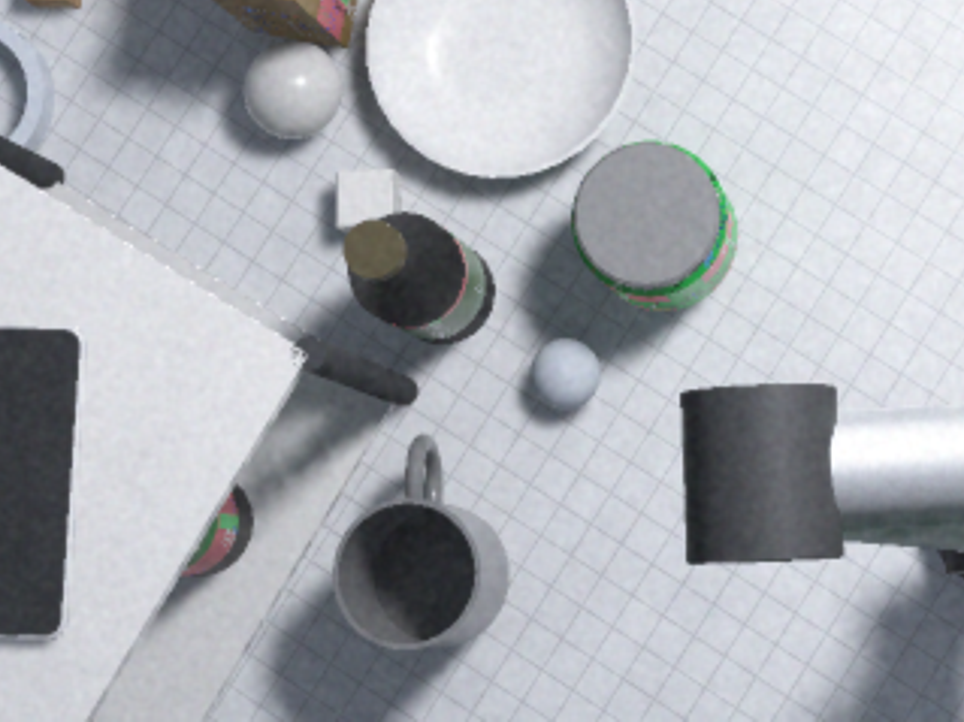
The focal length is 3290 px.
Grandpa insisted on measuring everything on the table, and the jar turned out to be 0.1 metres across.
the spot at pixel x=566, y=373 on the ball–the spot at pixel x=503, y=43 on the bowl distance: 0.22 metres.
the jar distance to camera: 1.91 metres.
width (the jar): 0.1 metres.
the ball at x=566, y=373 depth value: 1.98 metres.
